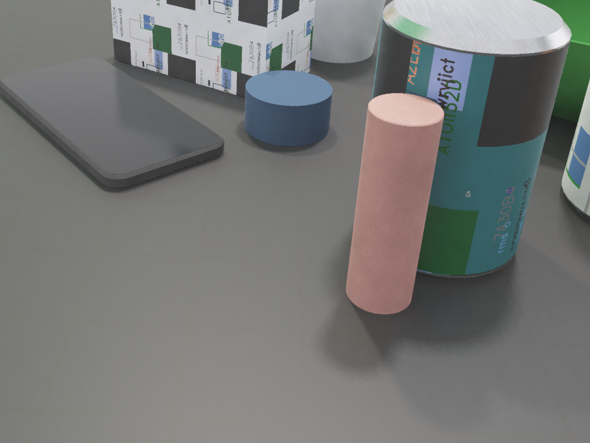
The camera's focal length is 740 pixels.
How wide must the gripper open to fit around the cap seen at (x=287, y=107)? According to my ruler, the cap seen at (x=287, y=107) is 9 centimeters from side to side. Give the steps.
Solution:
Physical size = 9.0 cm, as given
There's nothing to calculate: the width is 9.0 cm.
